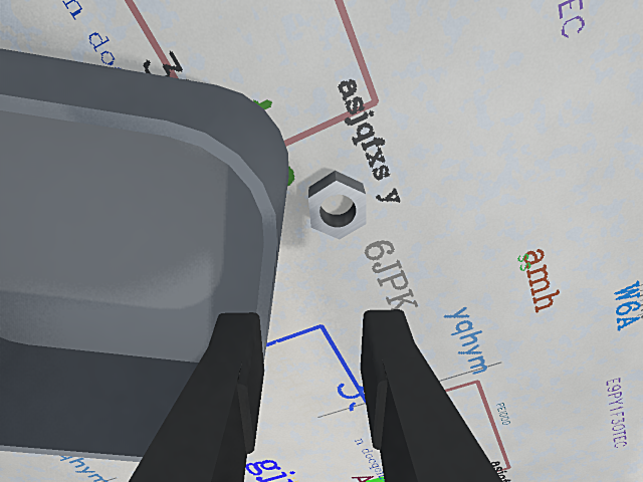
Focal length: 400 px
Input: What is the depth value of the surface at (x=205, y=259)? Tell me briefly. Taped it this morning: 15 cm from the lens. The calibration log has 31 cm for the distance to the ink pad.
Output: Using the given value, 15 cm.
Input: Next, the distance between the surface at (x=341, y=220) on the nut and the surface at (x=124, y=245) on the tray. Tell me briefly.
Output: Straight line: 8.1 cm.
